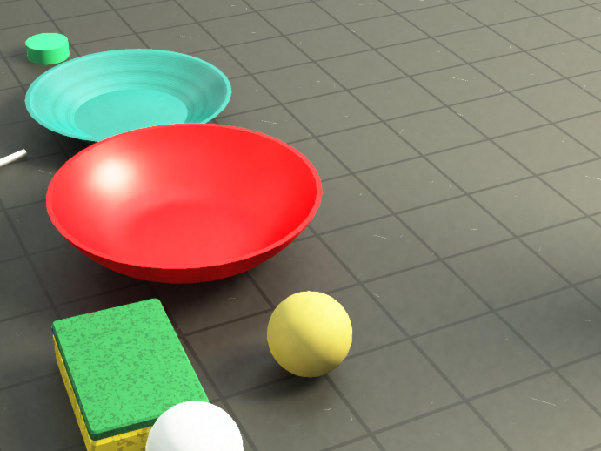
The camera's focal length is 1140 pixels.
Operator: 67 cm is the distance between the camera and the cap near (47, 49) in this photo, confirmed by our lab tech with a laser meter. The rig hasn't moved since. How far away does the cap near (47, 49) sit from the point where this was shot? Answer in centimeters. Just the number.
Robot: 67
